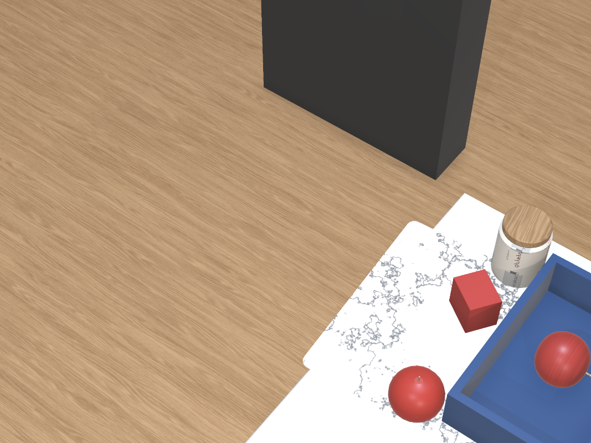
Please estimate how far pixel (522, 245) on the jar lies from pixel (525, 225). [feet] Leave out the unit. 0.1
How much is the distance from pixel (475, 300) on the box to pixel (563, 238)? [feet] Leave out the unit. 4.3
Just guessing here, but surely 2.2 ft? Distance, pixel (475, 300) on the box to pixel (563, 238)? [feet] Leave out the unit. 4.3
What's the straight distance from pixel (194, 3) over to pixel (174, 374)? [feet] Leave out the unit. 4.4
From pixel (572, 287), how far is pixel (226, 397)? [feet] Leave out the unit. 3.7
